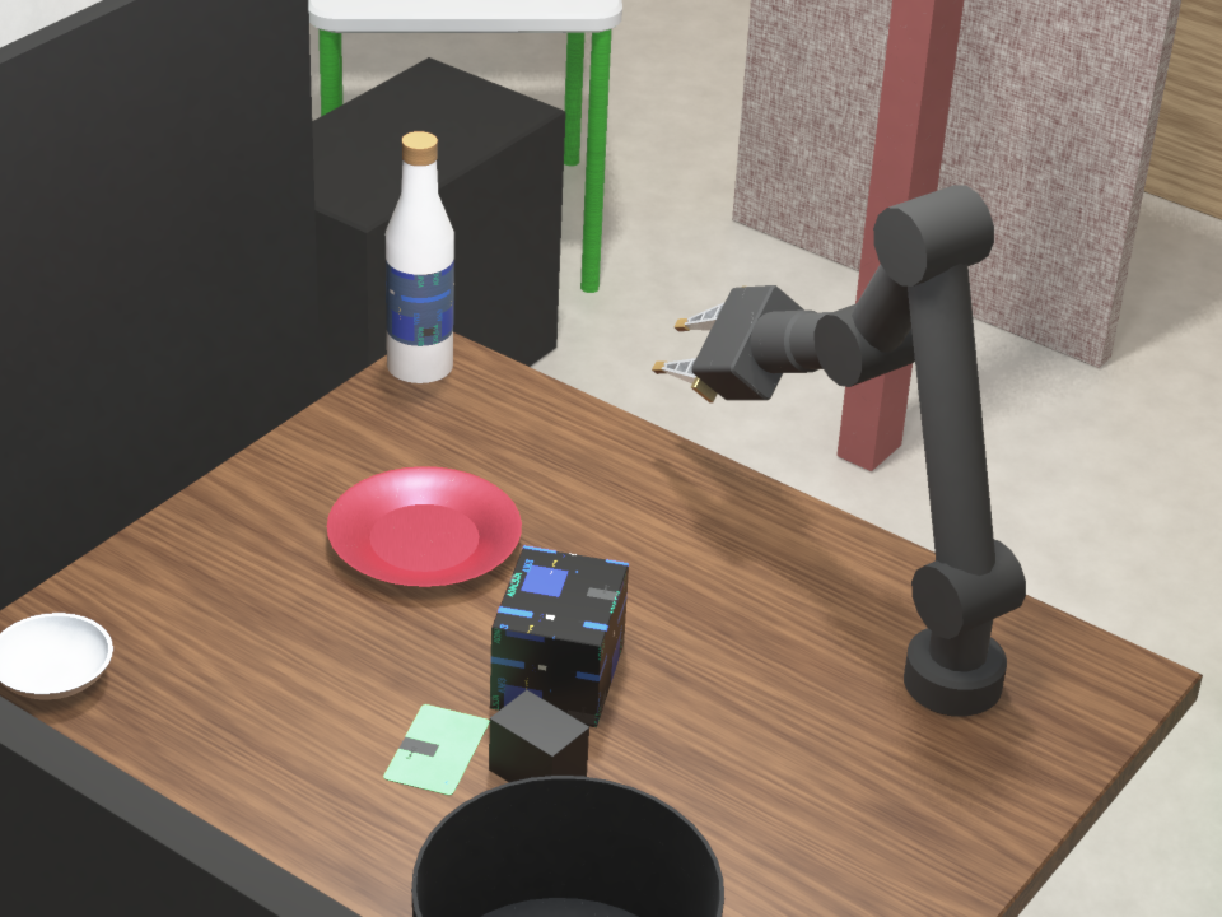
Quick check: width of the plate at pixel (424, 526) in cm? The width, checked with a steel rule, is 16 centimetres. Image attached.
16 centimetres
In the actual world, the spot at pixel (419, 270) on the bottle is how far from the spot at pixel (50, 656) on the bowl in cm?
49 centimetres
